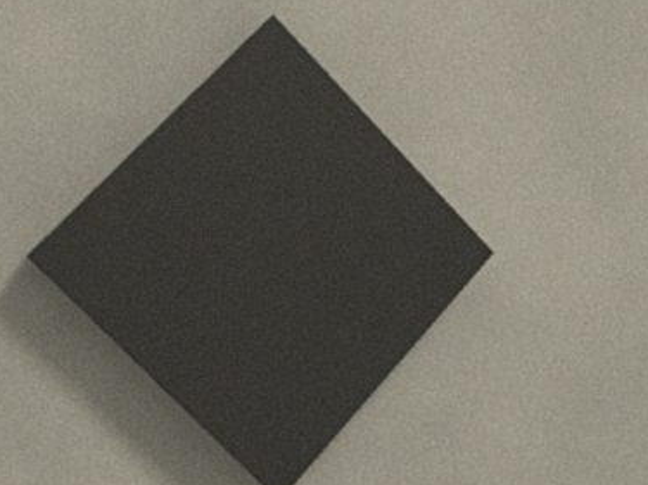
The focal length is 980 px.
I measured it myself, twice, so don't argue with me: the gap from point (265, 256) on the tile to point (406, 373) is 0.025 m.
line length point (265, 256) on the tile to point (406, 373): 0.025 m
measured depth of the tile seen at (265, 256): 0.113 m
